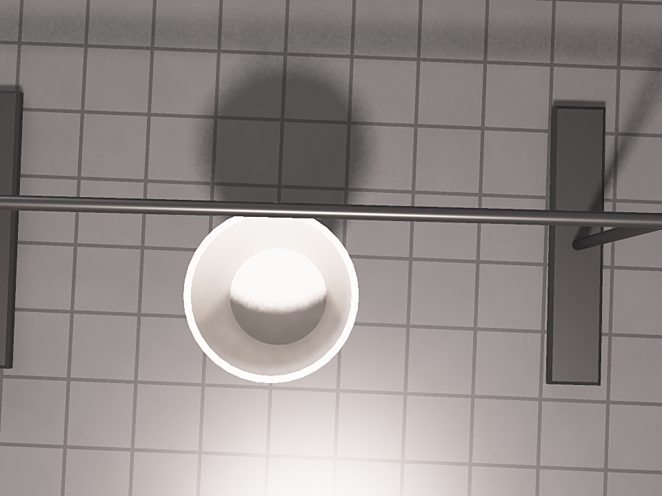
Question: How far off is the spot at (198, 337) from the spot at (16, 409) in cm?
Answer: 22.6cm

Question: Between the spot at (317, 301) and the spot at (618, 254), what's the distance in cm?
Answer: 20.8cm

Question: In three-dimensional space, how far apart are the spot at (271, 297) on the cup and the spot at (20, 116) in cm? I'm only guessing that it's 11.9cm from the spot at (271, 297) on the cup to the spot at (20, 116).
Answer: 21.2cm

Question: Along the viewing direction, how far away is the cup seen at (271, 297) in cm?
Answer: 63.6cm

